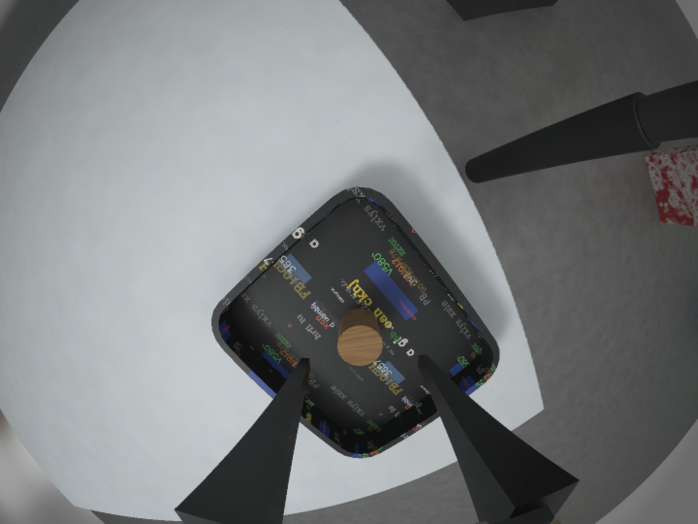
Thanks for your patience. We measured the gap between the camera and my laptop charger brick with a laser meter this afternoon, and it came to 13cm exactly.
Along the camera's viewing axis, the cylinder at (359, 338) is 23cm out.
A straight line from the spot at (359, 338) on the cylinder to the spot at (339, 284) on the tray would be 6cm long.
